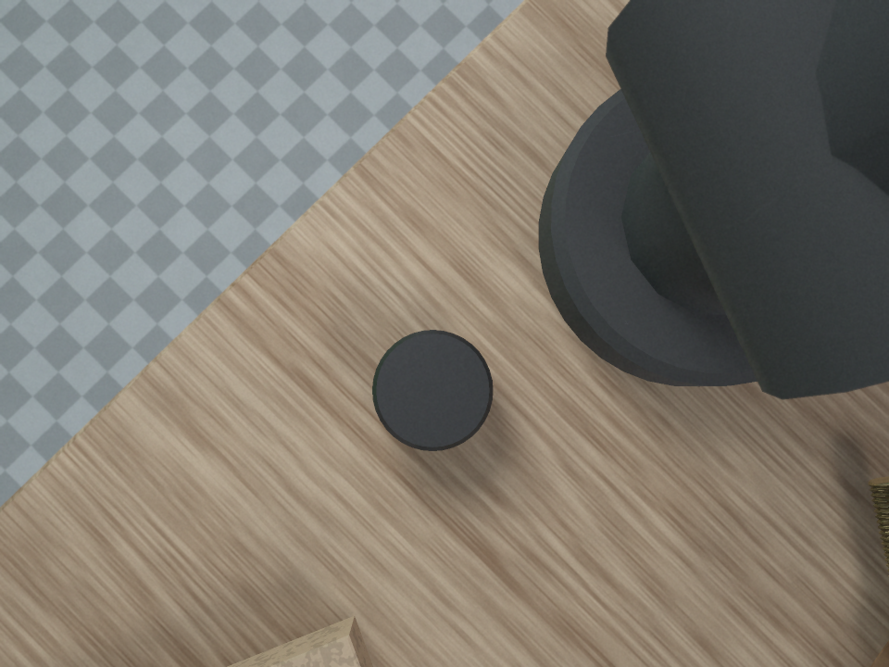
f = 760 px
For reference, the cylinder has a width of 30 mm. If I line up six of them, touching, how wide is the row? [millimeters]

That comes to 180 mm.

